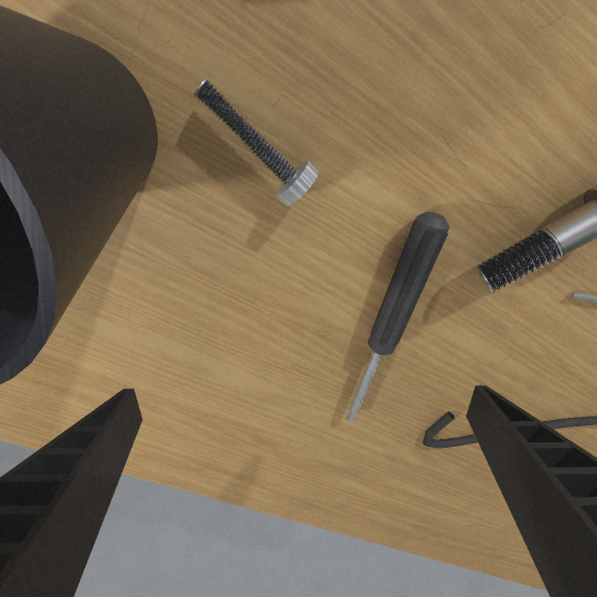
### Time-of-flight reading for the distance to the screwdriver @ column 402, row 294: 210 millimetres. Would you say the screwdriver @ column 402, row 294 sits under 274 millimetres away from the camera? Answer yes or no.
yes

